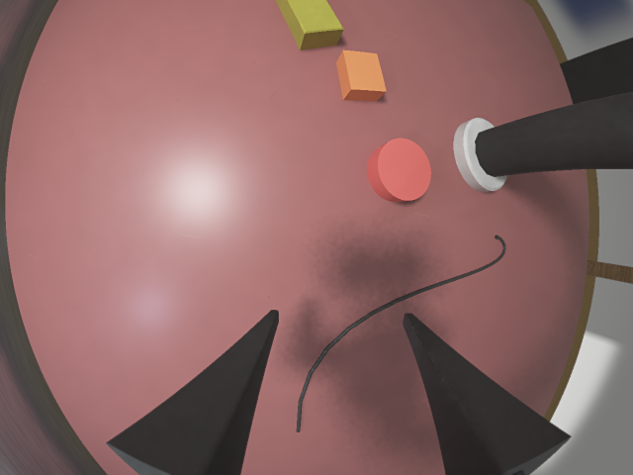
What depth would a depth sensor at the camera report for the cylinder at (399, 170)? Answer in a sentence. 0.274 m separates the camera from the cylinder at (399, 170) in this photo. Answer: The camera is 0.274 m from the cylinder at (399, 170).
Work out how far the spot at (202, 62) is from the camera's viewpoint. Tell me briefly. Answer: 0.243 m.
